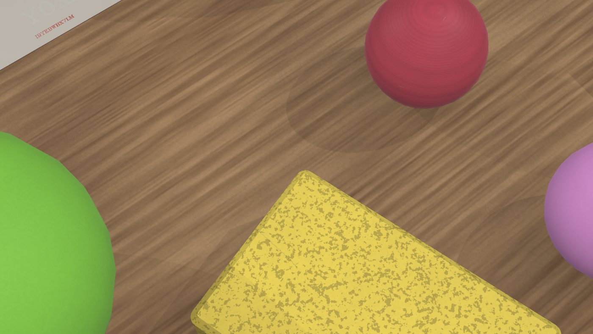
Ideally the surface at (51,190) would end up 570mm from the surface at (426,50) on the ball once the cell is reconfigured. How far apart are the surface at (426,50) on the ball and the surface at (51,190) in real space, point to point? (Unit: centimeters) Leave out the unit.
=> 11.5
